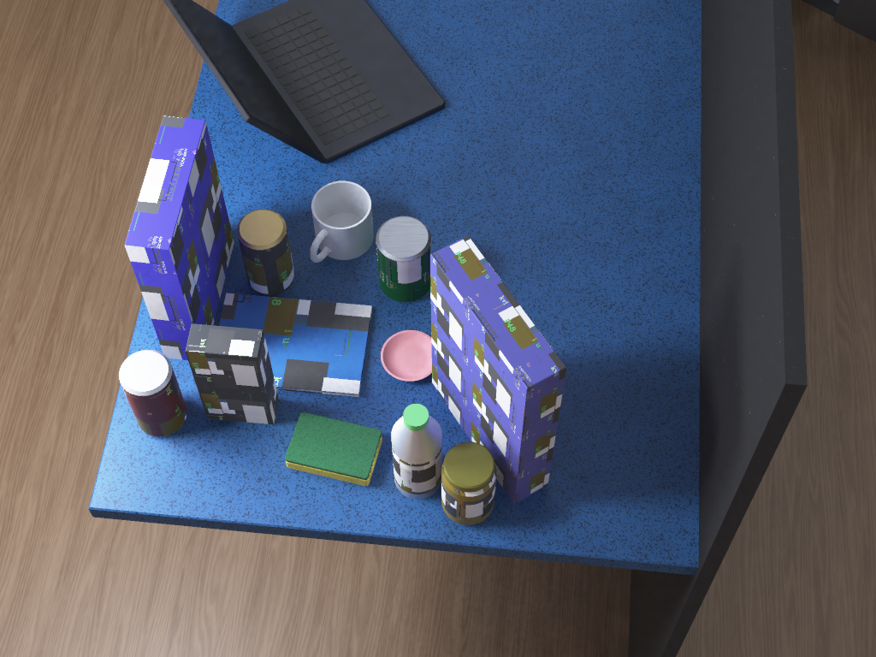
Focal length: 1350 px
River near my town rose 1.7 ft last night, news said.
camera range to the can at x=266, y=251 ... 5.8 ft
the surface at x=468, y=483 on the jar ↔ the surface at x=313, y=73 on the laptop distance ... 2.5 ft
